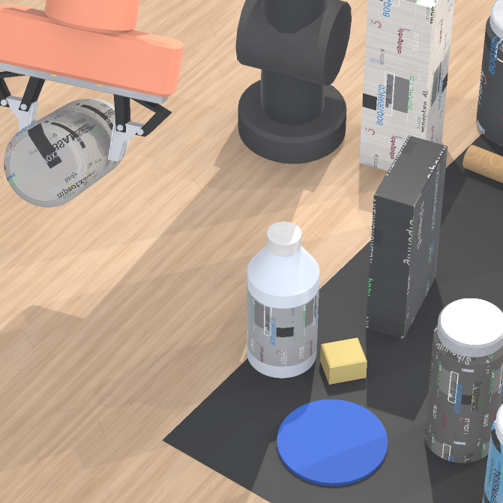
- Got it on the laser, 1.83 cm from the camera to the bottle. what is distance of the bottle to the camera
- That 1.83 cm doesn't fit this picture. I'd estimate 1.83 m.
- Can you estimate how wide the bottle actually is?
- My estimate is 0.06 m.
